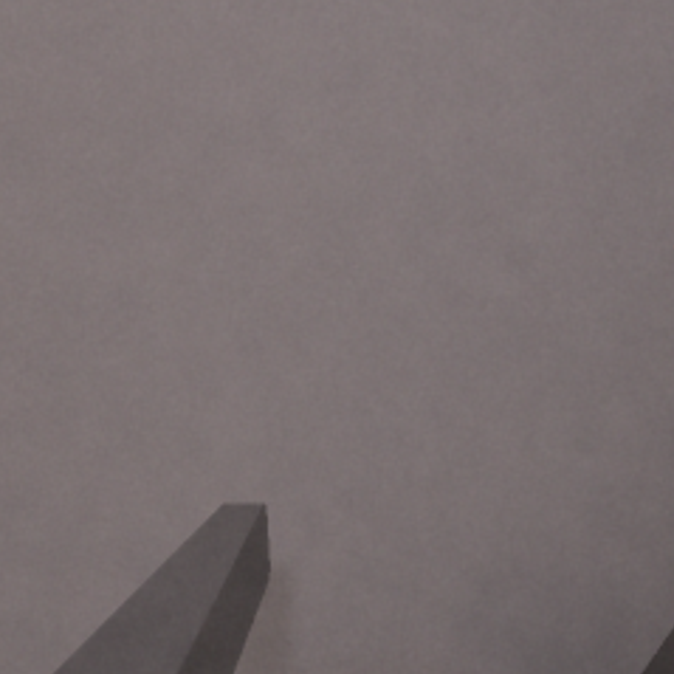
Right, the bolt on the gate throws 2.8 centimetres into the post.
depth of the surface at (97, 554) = 20.4 centimetres
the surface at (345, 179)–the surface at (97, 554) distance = 8.6 centimetres
